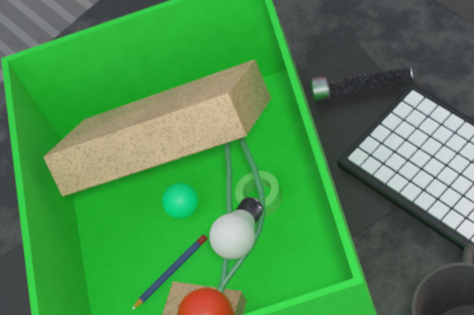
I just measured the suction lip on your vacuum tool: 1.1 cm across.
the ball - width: 3.8 cm
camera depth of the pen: 123.2 cm
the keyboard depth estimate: 119.2 cm
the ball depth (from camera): 124.5 cm
